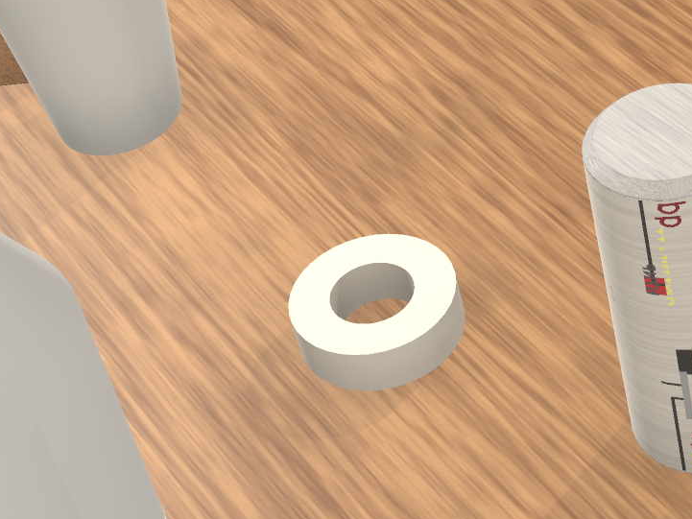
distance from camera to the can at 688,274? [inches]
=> 27.9 in
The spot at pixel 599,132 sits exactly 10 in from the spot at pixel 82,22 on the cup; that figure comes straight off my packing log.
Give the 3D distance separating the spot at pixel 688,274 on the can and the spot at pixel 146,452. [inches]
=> 8.3 in
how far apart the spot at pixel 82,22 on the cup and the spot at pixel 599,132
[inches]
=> 10 in
